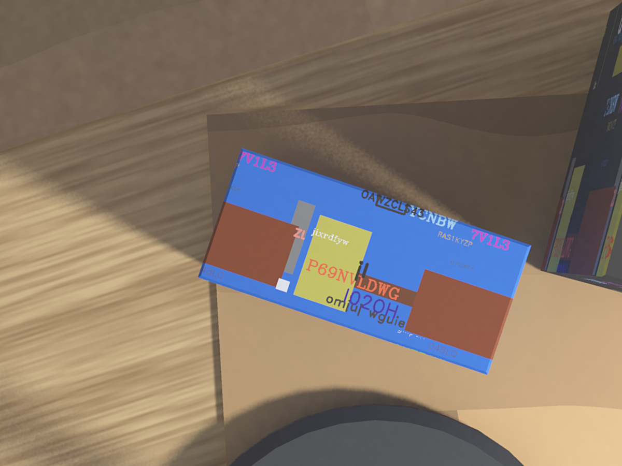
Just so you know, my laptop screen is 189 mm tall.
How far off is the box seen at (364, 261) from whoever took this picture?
about 685 mm
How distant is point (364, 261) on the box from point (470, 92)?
about 181 mm
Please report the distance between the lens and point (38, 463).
about 850 mm
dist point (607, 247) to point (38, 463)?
about 269 mm
